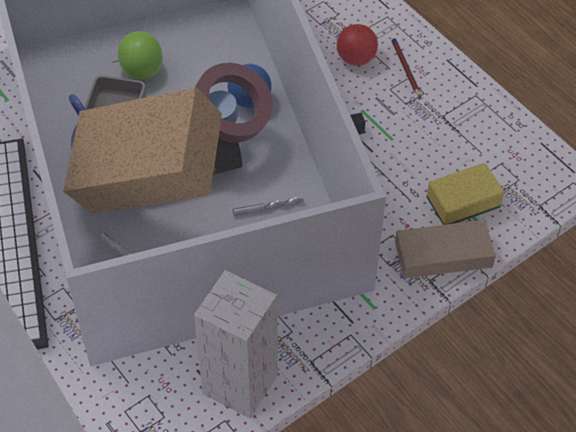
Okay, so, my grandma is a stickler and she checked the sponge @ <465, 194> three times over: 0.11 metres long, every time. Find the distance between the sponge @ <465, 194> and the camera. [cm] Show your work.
Actual size = 11.0 cm (from the question)
Edge pixels: (431, 206), (497, 183)
Apparent size = sqrt((497 - 431)^2 + (206 - 183)^2) = 70 px
Focal length: about 1240 px
Distance = focal length * actual size / apparent size = 1240 * 11.0 / 70 = 194.9 cm
